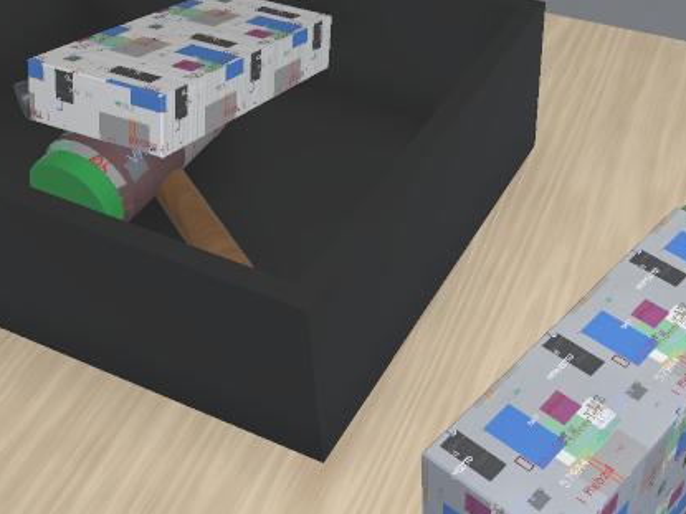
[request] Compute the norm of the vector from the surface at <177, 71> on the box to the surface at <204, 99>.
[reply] around 21 mm
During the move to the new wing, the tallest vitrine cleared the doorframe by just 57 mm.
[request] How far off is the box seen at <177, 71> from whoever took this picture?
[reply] around 646 mm
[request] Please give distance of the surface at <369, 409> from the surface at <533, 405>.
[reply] around 263 mm
